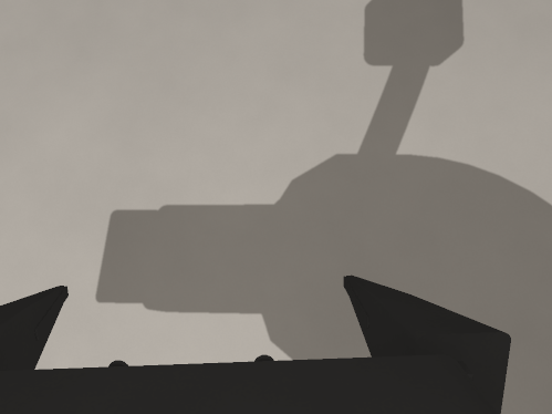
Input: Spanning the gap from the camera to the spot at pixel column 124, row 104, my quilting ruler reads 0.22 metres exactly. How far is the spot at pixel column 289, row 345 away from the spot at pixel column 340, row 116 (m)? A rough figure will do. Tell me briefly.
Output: Straight line: 0.11 metres.
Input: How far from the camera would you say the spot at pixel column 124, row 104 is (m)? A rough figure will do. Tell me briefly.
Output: 0.22 metres from the camera.
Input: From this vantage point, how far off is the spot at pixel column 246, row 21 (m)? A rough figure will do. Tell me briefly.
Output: The camera is 0.23 metres from the spot at pixel column 246, row 21.
